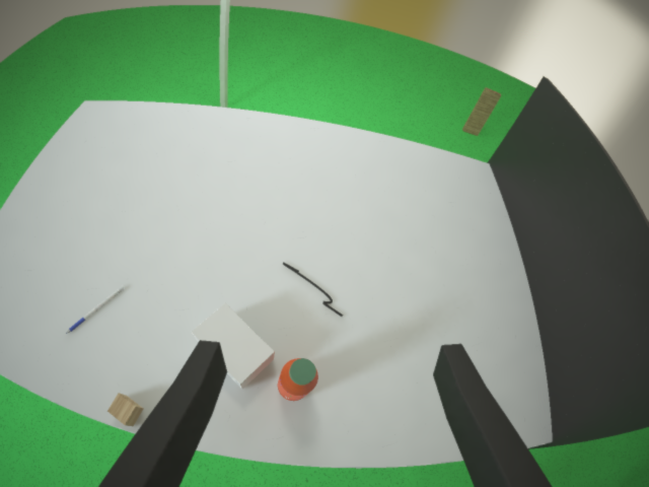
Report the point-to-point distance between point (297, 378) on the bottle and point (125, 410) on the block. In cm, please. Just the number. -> 25.9
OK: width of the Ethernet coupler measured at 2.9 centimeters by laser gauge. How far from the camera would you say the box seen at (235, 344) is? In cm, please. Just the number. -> 41.6
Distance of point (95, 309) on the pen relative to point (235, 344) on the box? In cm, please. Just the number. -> 26.3
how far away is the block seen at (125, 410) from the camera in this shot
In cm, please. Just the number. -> 34.2
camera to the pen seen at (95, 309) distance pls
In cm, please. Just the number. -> 43.4
